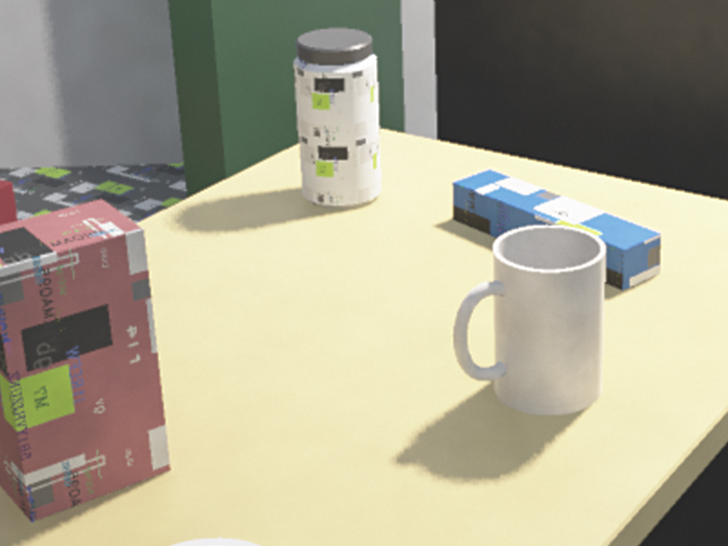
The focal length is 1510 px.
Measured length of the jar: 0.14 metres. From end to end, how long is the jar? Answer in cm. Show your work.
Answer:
True size = 14.0 cm, as given
So the length is 14.0 cm.
